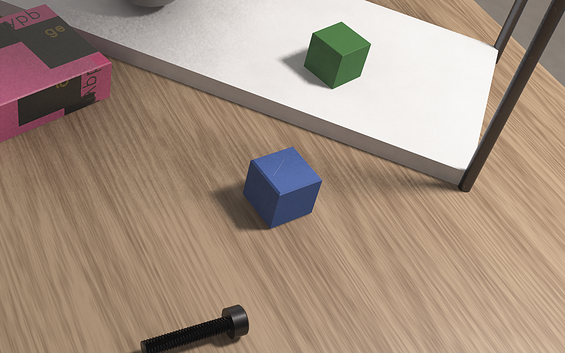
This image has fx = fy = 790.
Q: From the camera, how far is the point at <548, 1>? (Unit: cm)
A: approximately 255.8 cm
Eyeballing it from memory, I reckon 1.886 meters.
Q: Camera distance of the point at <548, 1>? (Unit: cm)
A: approximately 255.8 cm
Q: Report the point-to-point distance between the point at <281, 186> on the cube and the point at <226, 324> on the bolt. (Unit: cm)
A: approximately 8.4 cm
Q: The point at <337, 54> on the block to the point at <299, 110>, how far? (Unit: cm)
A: approximately 4.3 cm
